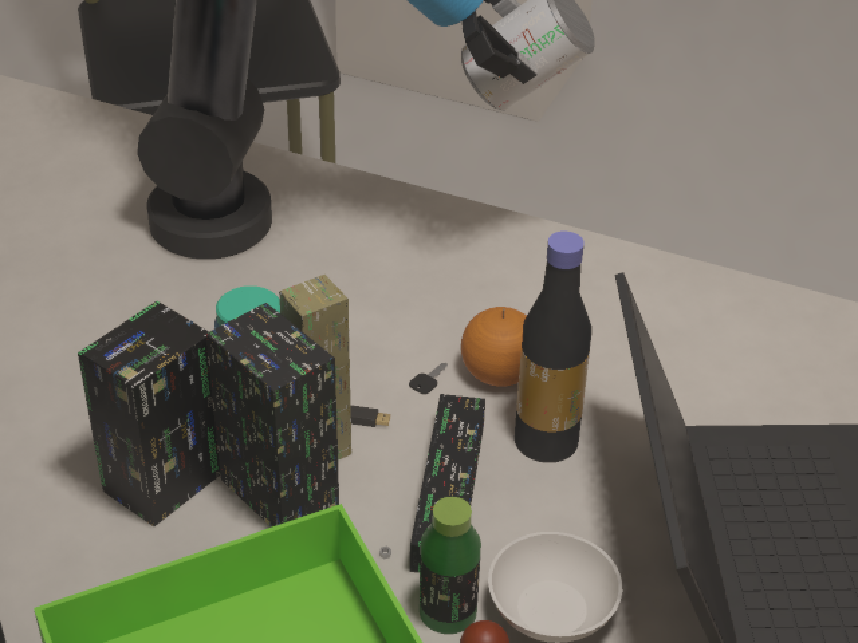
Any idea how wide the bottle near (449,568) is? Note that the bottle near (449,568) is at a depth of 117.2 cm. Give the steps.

Depth = 117.2 cm (your figure)
Opposite edges: (420, 565), (479, 565)
Span in pixels = 479 - 420 = 59 px
Focal length ≈ 1460 px
True span = depth · span in pixels / focal length = 117.2 · 59 / 1460 = 4.7 cm
